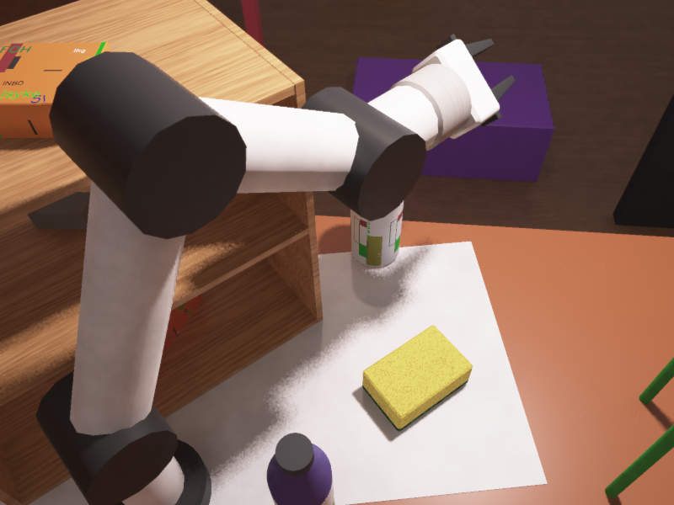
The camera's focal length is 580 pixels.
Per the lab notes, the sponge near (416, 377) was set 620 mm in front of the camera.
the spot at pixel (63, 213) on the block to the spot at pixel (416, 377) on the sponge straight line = 397 mm
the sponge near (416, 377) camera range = 620 mm
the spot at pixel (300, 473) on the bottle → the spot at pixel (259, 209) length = 266 mm
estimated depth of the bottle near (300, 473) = 441 mm
